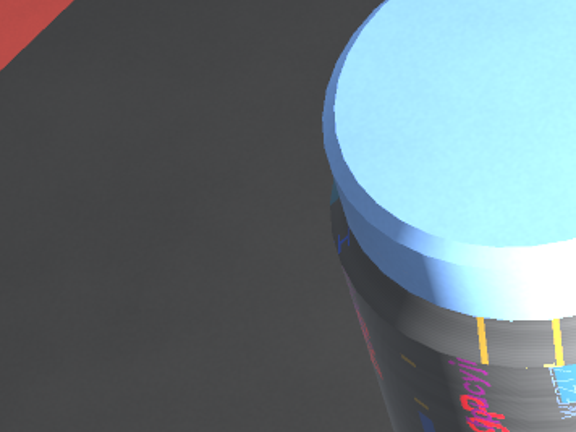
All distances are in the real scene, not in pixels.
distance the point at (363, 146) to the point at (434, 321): 1 in
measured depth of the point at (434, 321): 20 in
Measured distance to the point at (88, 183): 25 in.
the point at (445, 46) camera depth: 19 in
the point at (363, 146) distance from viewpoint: 18 in
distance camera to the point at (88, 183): 25 in
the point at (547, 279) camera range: 18 in
